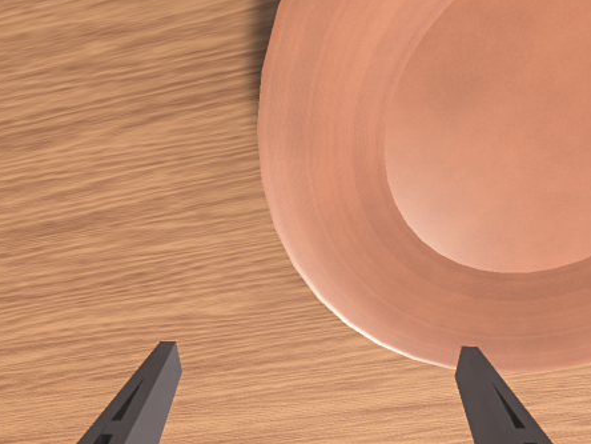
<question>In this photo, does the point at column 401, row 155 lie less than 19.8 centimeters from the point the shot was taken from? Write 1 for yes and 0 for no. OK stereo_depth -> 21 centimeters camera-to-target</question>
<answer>0</answer>
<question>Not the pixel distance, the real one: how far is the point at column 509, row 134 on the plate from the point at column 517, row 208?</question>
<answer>I get 4.2 centimeters.</answer>
